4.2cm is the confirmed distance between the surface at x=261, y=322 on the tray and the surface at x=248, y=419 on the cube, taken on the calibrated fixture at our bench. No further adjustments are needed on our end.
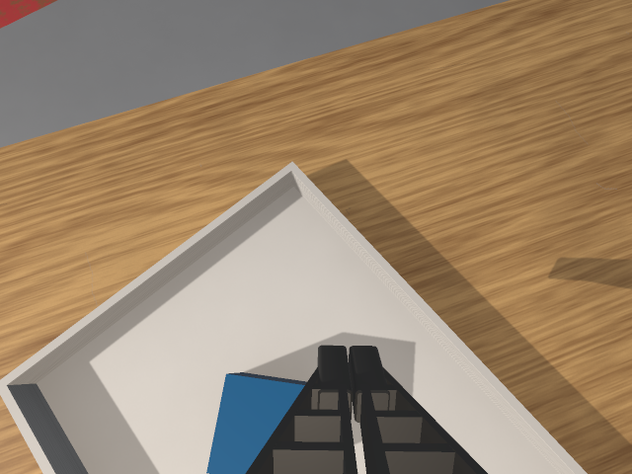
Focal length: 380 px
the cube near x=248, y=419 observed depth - 11.6cm.
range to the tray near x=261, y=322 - 15.3cm.
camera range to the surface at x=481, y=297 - 15.7cm.
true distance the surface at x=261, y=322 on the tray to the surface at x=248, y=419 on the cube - 4.2cm.
